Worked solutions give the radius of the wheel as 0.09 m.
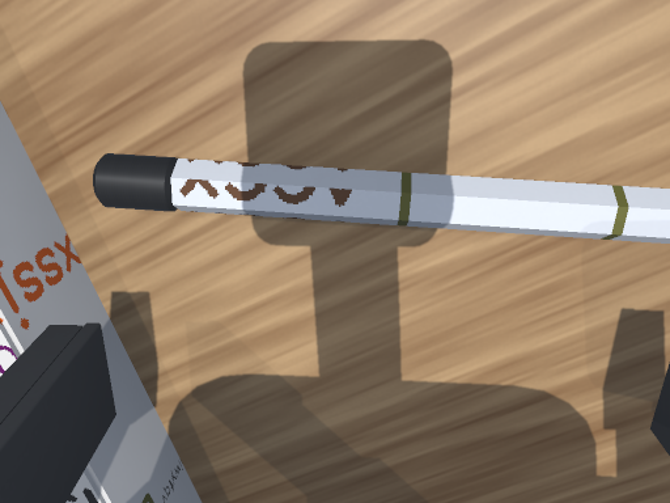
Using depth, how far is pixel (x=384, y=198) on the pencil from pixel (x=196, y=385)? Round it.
0.06 m
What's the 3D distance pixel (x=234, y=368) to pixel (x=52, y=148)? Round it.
0.06 m
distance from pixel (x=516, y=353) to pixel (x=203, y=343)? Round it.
0.06 m
